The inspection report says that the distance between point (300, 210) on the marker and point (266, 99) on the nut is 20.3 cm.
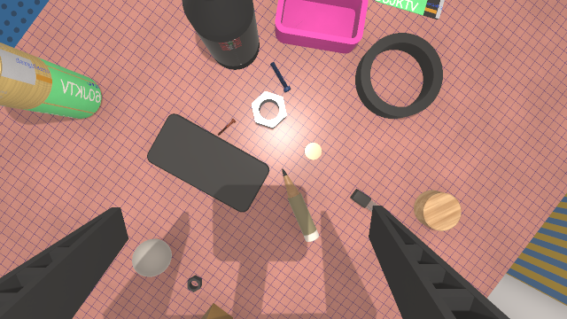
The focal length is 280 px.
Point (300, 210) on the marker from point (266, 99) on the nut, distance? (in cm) 20.3 cm
